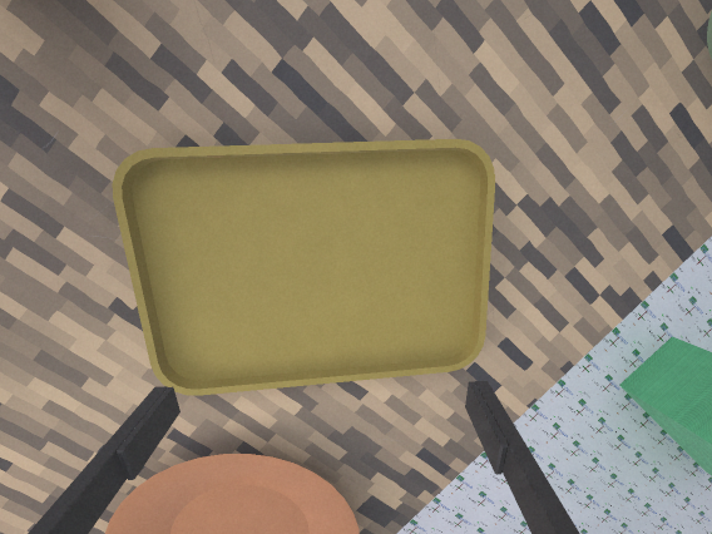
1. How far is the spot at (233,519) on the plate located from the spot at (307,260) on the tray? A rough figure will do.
approx. 9 inches
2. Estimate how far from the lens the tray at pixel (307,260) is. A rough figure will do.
approx. 8 inches
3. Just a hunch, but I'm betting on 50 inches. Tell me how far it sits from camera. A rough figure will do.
approx. 8 inches
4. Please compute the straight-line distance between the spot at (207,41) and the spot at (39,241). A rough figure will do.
approx. 7 inches
